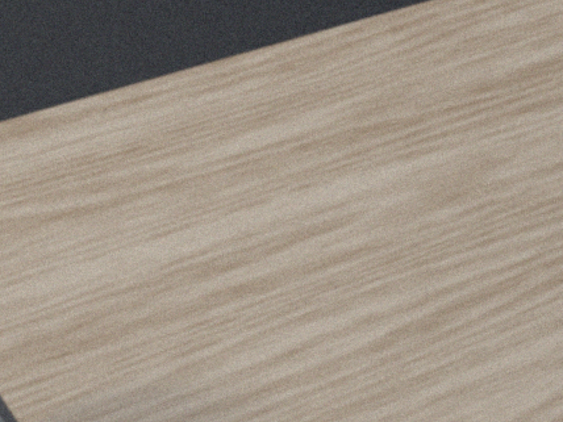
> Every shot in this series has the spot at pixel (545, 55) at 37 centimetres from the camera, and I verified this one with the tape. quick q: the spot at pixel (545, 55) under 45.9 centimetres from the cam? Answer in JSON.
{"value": true}
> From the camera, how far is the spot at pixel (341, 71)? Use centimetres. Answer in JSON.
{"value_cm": 36.6}
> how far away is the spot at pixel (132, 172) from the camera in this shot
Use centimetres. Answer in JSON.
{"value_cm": 33.7}
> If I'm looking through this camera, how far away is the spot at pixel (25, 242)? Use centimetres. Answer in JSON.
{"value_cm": 32.1}
